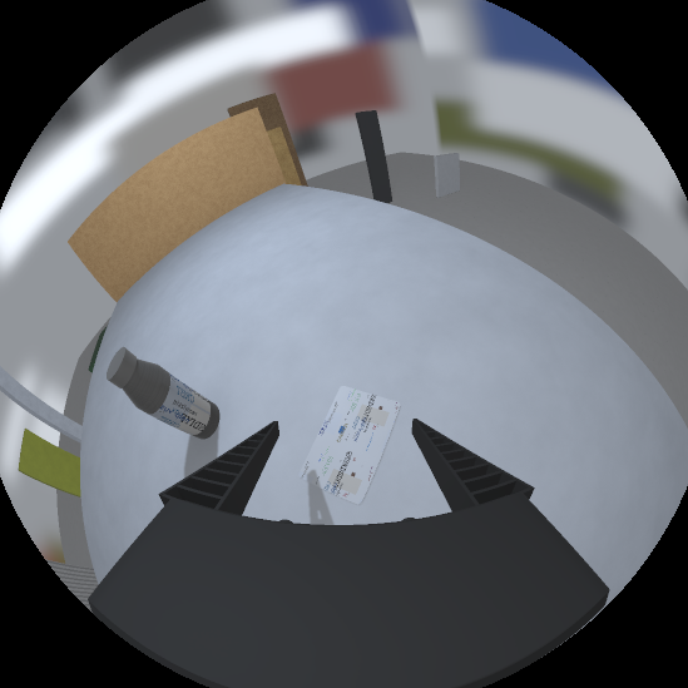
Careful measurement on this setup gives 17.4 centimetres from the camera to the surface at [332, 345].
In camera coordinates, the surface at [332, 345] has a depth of 17.4 centimetres.
